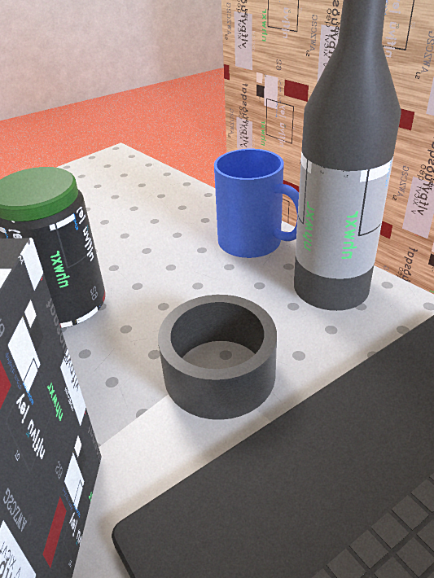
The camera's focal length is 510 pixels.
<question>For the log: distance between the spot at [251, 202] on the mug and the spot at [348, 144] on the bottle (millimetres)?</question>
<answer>153</answer>
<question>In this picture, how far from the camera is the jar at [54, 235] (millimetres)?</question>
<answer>426</answer>
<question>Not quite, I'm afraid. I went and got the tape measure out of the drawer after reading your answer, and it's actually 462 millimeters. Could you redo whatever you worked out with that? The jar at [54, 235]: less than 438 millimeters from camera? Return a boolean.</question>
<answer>false</answer>
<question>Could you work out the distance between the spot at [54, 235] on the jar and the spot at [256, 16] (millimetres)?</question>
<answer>651</answer>
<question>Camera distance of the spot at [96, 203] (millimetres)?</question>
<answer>739</answer>
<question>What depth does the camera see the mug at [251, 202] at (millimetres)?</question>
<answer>569</answer>
